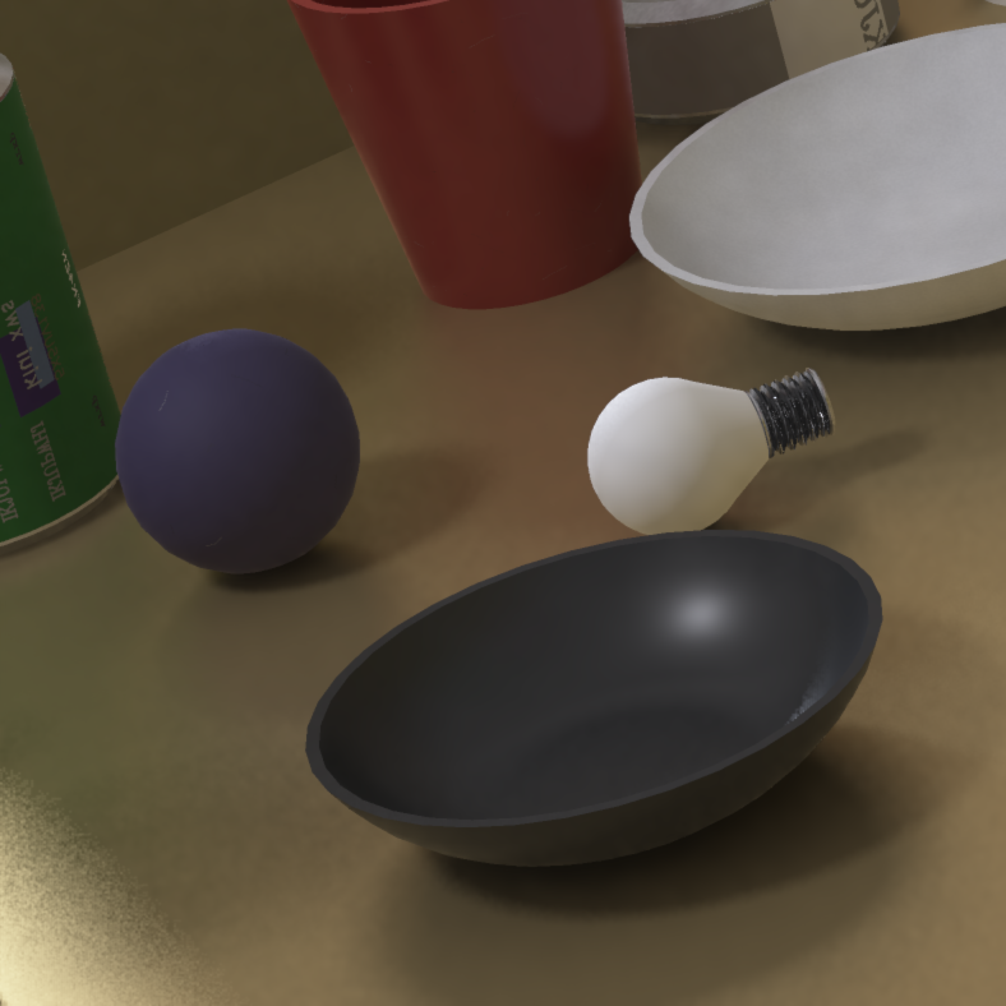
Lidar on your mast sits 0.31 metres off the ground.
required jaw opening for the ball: 0.06 metres
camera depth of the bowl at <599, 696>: 1.6 metres
